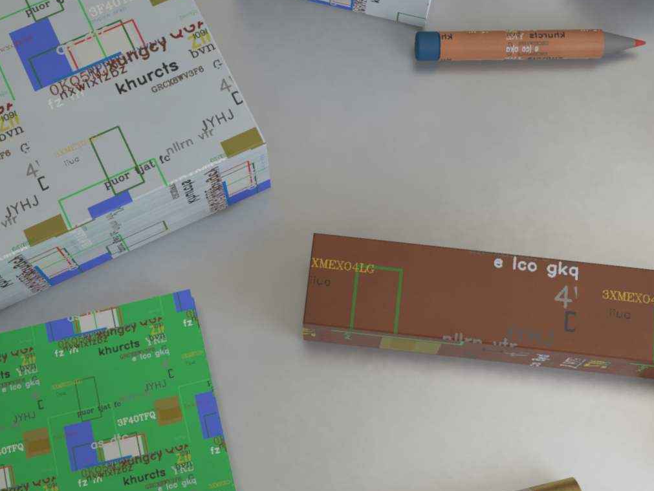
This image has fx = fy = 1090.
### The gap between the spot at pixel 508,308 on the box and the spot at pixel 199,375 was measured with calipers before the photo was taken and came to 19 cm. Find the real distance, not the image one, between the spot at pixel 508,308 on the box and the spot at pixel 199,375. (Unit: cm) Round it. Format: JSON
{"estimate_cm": 19}

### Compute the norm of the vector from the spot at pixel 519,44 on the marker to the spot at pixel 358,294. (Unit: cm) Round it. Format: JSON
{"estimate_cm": 21}

